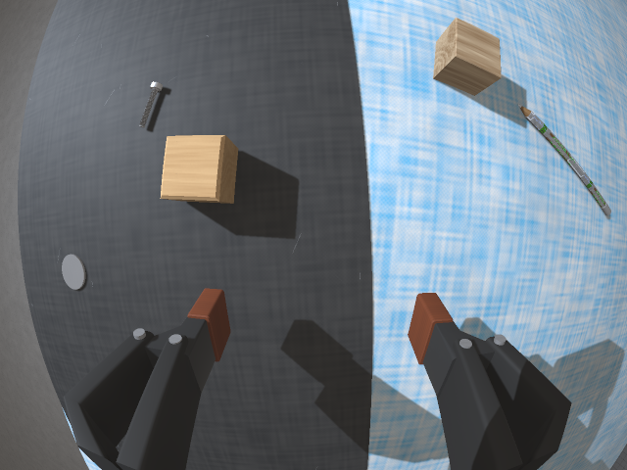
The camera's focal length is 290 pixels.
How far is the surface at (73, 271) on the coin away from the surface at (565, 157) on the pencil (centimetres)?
Around 36cm.
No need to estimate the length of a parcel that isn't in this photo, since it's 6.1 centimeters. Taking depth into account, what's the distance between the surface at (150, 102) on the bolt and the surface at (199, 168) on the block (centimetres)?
Around 7cm.
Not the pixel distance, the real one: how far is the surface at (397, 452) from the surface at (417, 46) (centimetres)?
Around 28.4cm.
